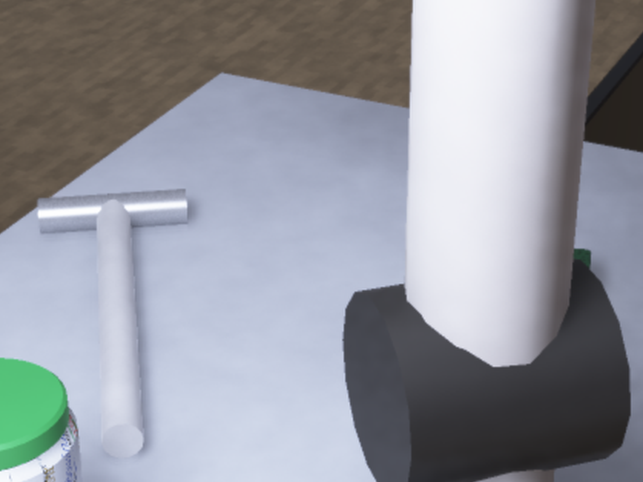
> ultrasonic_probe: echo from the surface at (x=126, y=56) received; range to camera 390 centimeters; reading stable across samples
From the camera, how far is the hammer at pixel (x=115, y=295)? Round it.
The camera is 118 centimeters from the hammer at pixel (x=115, y=295).
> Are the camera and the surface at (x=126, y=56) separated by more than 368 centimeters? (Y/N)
Y.
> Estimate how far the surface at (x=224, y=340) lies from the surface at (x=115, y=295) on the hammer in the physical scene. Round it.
8 centimeters
